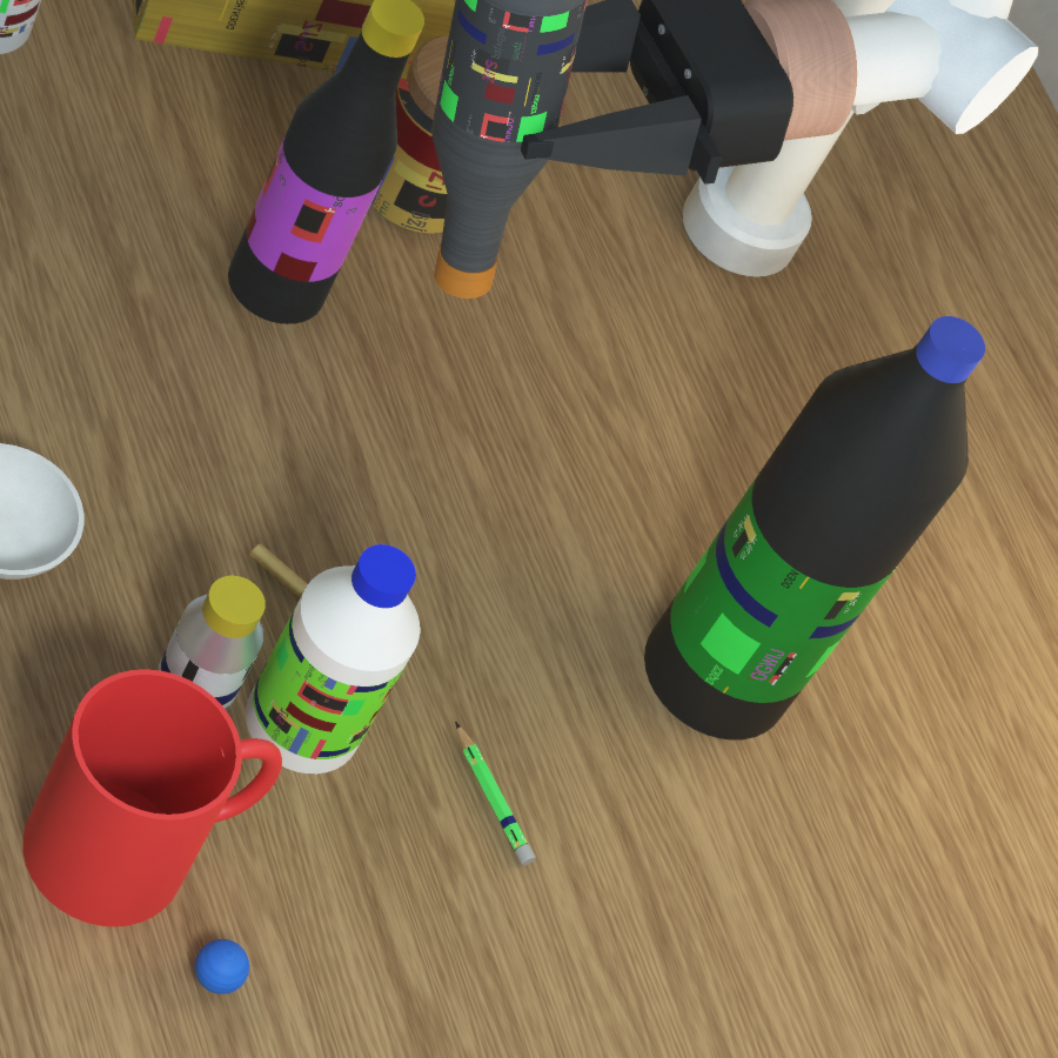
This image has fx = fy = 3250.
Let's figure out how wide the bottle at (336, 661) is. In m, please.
0.06
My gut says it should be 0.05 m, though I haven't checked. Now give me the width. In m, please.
0.06
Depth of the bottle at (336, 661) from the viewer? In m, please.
1.65
